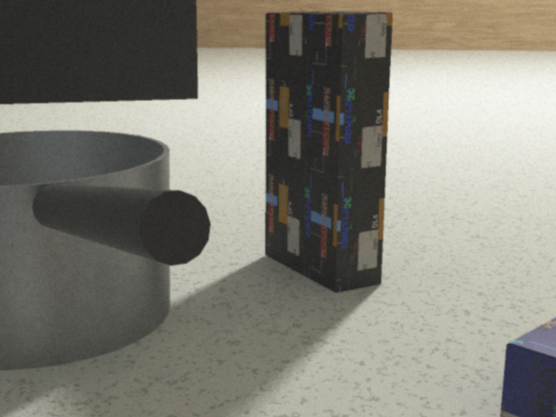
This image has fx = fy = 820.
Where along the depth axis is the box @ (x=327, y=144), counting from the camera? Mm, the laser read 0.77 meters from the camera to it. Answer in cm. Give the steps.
Distance ≈ 77.0 cm (given)
So the depth is 77.0 cm.
